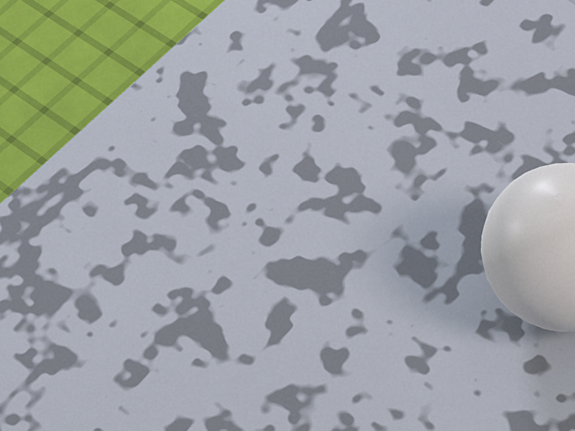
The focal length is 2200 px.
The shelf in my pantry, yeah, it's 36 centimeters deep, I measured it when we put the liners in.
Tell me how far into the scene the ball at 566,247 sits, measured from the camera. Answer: 50.1 centimeters
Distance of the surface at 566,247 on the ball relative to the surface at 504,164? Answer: 6.7 centimeters
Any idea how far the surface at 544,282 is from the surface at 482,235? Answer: 2.4 centimeters
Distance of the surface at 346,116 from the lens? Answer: 58.3 centimeters
